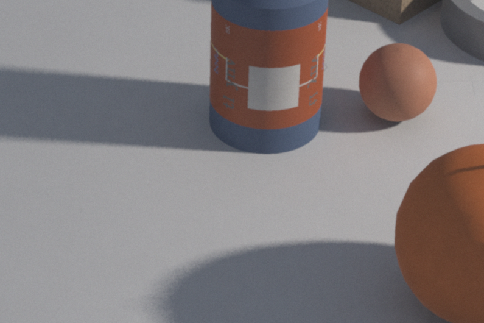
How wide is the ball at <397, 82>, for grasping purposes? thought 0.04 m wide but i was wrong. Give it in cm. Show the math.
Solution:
Distance ~ 76.9 cm
Endpoints: (358, 82), (436, 82)
Apparent size = 436 - 358 = 78 px
Focal length ~ 1530 px
Real size = distance * apparent size / focal length = 76.9 * 78 / 1530 = 3.9 cm
